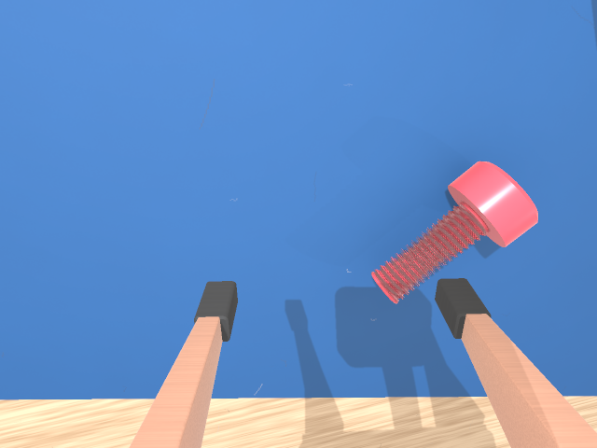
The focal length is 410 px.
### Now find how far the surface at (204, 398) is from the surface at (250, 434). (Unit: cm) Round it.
approx. 21 cm

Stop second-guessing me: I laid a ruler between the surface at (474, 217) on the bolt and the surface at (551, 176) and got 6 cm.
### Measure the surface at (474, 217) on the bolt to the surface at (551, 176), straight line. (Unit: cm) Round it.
6 cm

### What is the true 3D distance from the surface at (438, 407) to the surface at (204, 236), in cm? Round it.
approx. 19 cm

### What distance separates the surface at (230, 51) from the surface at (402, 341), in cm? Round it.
approx. 18 cm

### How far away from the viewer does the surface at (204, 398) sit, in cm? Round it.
approx. 8 cm

